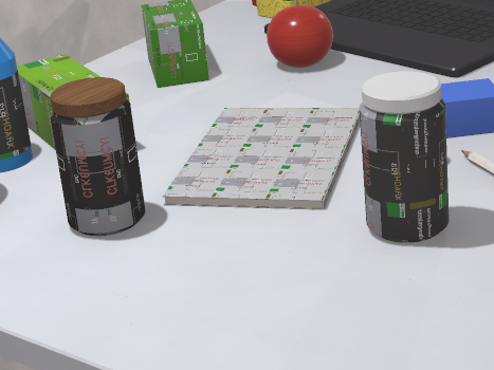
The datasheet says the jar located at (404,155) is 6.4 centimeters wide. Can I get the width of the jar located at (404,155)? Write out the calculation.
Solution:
True size ≈ 6.4 cm (as stated)
No estimate is needed, so the answer is 6.4 cm.
